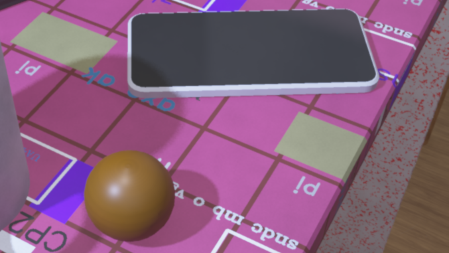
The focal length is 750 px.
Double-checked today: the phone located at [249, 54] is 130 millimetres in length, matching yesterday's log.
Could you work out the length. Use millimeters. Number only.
130
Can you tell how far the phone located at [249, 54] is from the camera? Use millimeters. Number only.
400
